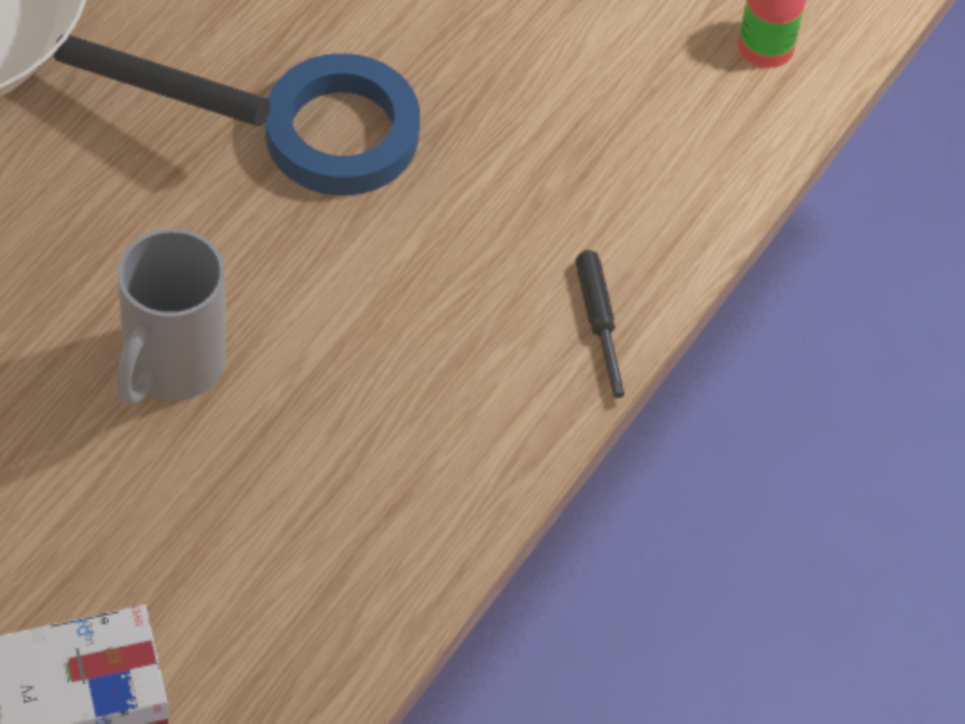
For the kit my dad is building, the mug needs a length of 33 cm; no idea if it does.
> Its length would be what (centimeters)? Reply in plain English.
Roughly 12 cm.
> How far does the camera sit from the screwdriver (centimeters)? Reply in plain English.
Around 215 cm.
